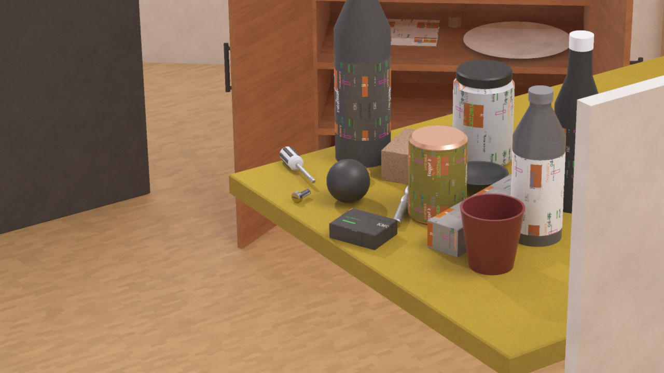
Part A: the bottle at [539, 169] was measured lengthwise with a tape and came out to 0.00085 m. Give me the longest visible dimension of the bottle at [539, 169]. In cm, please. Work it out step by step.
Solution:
0.00085 m can't be right, so I'll go by the picture.
Depth: about 221.2 cm
Opposite edges: (535, 246), (541, 85)
Apparent size = sqrt((541 - 535)^2 + (246 - 85)^2) = 161 px
Focal length: about 1820 px
True size = depth * apparent size / focal length = 221.2 * 161 / 1820 = 19.6 cm
